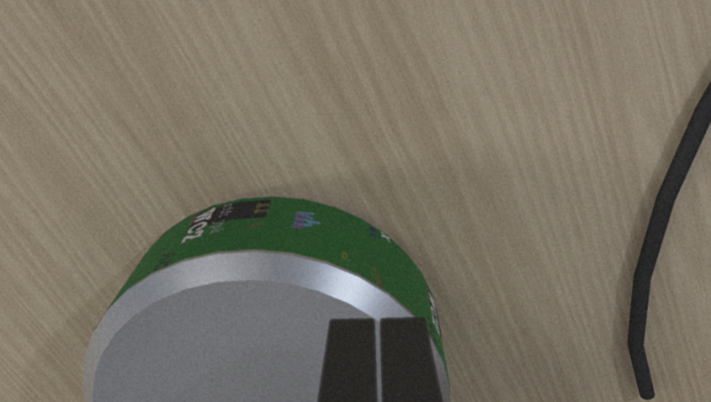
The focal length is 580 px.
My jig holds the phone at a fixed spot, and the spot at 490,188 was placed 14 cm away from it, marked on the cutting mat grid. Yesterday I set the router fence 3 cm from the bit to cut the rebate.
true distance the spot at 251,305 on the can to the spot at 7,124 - 7 cm
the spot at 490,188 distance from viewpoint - 14 cm
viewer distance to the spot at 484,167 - 14 cm
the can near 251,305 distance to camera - 11 cm
